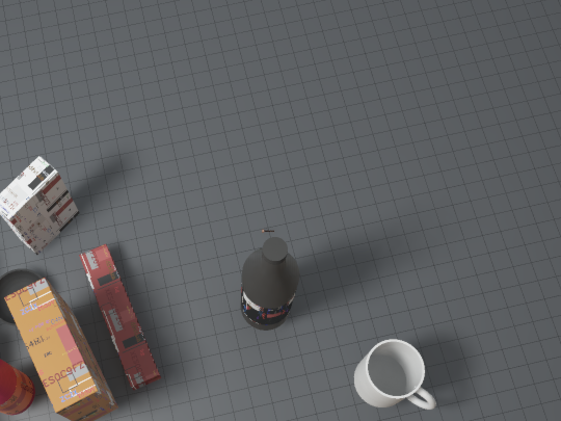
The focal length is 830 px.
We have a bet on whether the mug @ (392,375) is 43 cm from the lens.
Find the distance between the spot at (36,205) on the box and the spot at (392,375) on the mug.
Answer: 57.5 cm
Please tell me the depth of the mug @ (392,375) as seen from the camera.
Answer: 124.1 cm
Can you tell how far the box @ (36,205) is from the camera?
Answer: 115.1 cm
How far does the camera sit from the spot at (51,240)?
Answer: 128 cm
